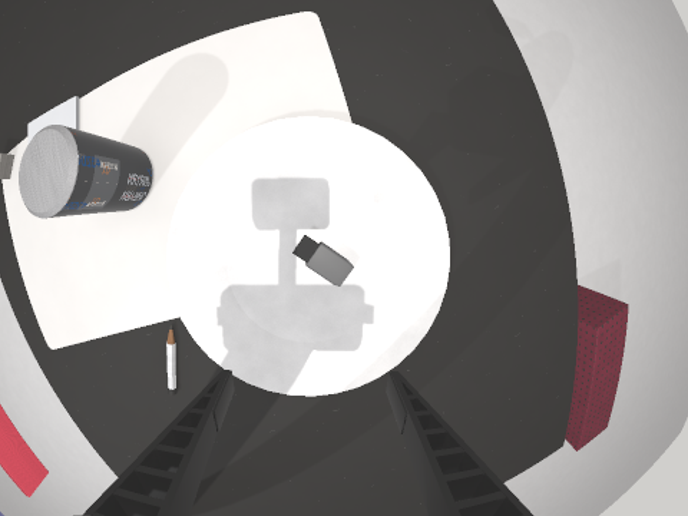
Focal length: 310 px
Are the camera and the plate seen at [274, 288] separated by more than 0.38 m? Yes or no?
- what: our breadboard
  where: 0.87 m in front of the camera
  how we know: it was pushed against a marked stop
No.
